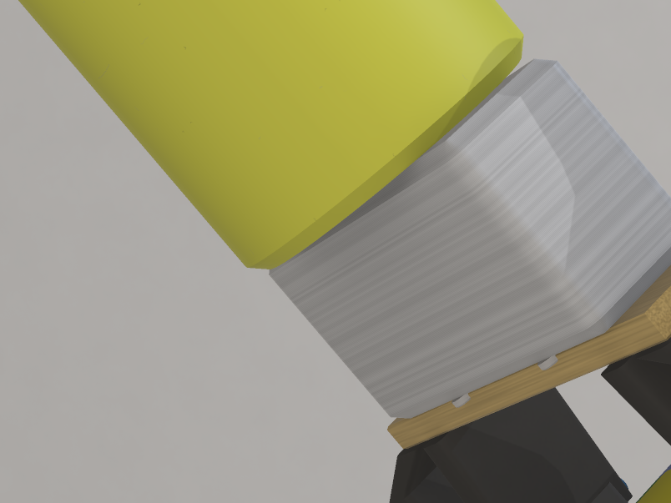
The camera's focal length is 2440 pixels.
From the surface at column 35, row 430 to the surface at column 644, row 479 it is 907 mm.
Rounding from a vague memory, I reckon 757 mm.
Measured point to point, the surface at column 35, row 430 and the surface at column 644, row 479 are 907 mm apart.
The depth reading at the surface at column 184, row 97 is 419 mm.
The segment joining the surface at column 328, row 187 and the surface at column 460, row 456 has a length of 81 mm.
